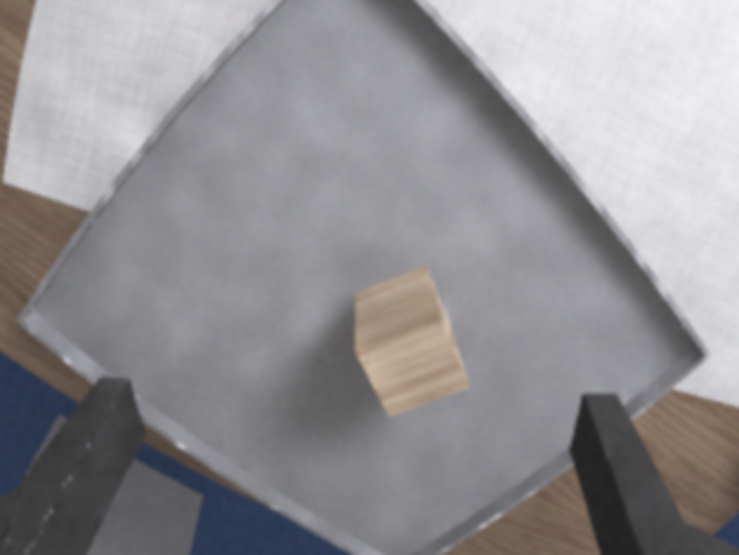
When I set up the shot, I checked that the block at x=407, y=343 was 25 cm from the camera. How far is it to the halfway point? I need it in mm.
125
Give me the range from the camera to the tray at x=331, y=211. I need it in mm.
282
